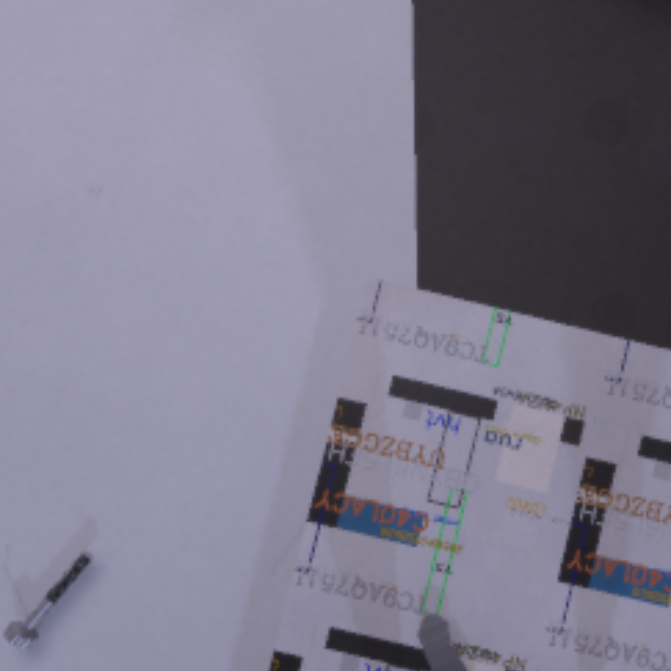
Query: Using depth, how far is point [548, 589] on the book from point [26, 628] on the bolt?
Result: 12.8 cm.
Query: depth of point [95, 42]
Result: 22.5 cm.
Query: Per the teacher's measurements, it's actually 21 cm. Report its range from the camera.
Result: 21 cm.
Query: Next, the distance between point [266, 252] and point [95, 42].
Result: 6.7 cm.
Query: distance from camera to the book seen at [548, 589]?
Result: 13.3 cm.
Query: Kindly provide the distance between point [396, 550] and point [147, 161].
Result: 11.5 cm.
